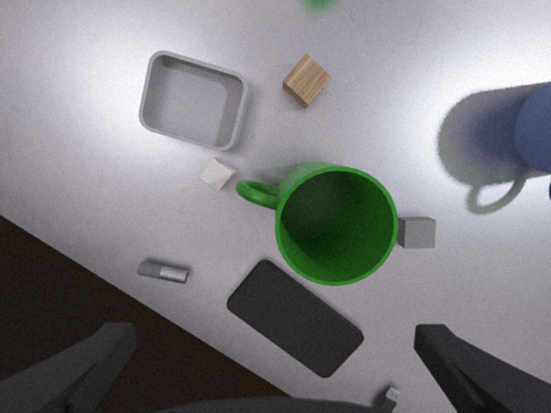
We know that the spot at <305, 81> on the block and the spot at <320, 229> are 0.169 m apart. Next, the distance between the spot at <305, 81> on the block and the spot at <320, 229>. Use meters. 0.169
